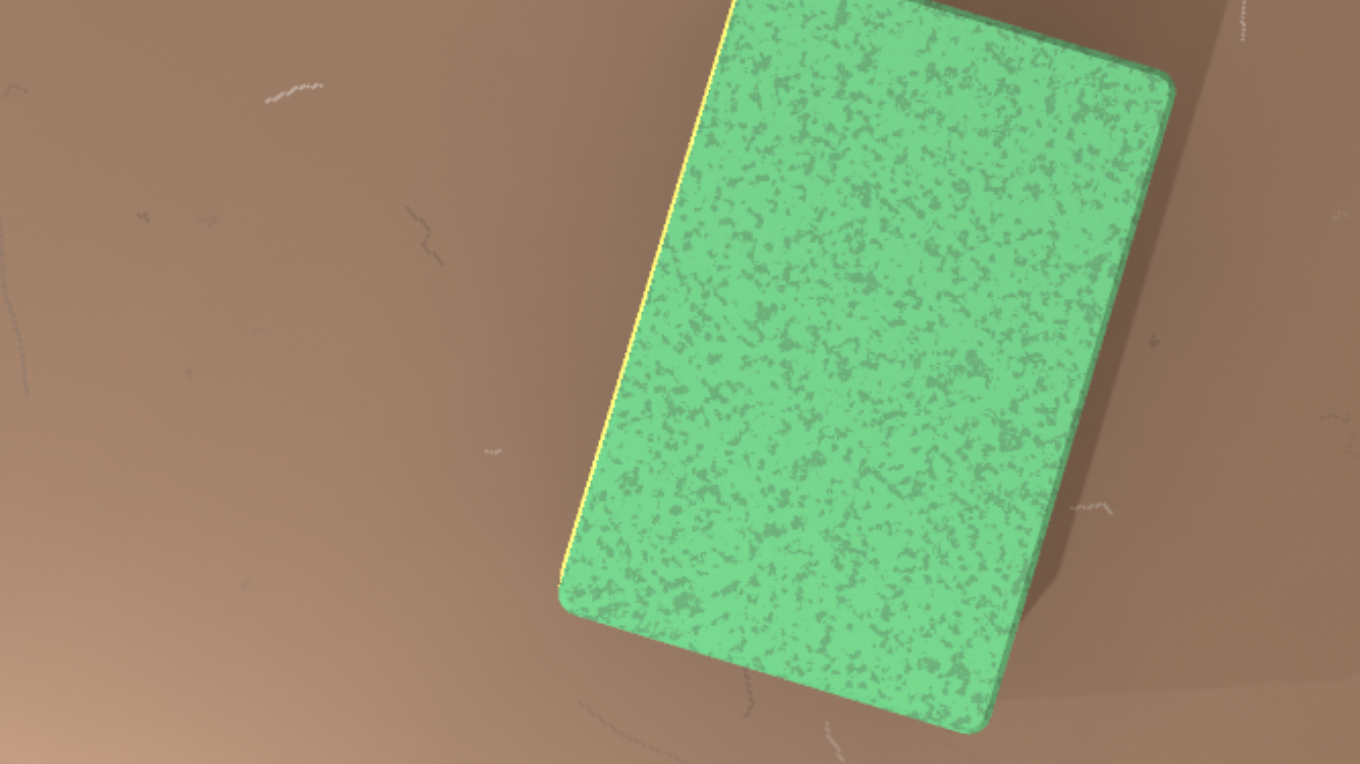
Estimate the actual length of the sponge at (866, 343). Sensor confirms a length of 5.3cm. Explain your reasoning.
Physical span = 5.3 cm, as given
No estimate is needed, so the answer is 5.3 cm.
